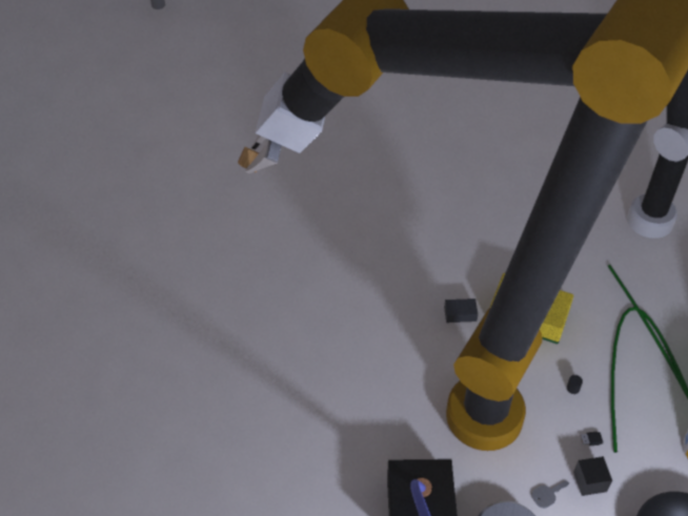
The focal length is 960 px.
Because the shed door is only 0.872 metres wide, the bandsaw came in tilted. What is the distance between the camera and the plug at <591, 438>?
About 1.301 metres from the camera.
